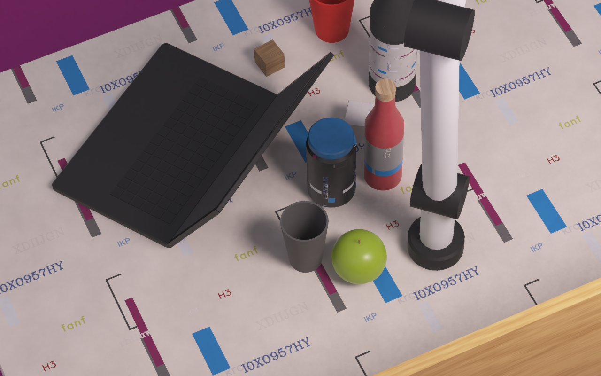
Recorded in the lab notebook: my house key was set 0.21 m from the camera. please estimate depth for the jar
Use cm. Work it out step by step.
True size ≈ 7.4 cm
Opposite edges: (306, 162), (355, 162)
Size in the image = 355 - 306 = 49 px
Focal length ≈ 1870 px
Distance from the camera = focal length * true size / size in the image = 1870 * 7.4 / 49 = 282.4 cm
